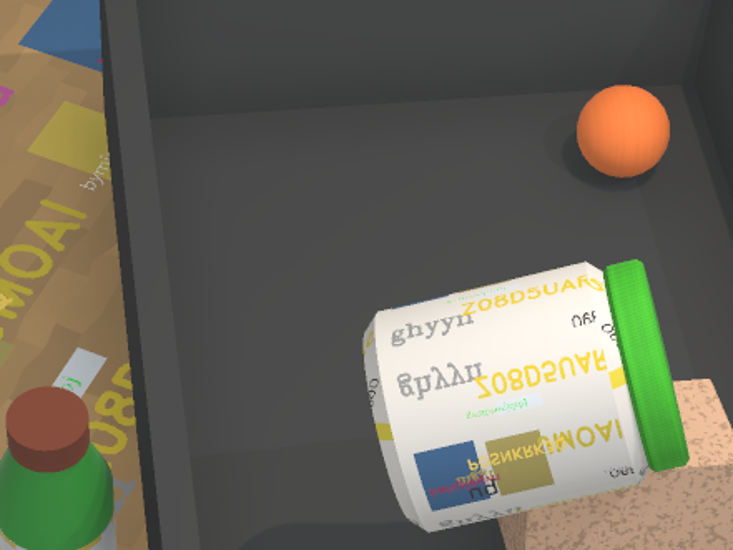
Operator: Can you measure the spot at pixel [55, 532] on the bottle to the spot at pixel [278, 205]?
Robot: roughly 28 centimeters
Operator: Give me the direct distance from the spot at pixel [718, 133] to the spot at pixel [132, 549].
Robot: roughly 36 centimeters
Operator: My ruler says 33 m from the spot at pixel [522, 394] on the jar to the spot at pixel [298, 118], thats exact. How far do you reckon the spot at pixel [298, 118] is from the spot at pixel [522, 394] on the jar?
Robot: It looks closer to 33 centimeters, so I'd double-check that 33 m.
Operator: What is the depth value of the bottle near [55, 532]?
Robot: roughly 88 centimeters
